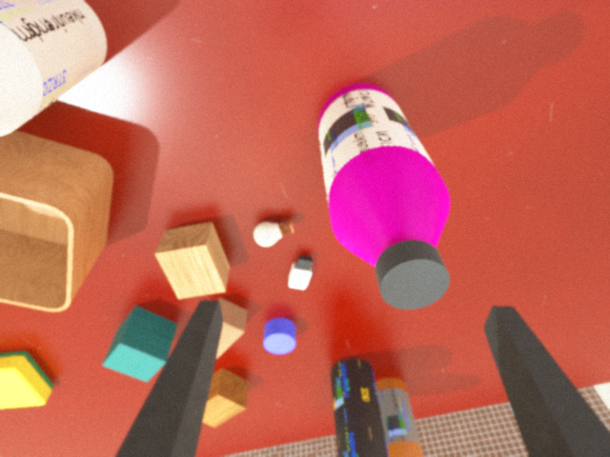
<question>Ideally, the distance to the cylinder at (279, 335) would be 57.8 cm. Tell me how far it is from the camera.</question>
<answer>Roughly 43.6 cm.</answer>
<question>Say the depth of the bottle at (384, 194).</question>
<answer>Roughly 19.4 cm from the viewpoint.</answer>
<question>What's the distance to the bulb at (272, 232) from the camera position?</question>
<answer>36 cm from the camera.</answer>
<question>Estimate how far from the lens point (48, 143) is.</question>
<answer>Estimated at 31.9 cm.</answer>
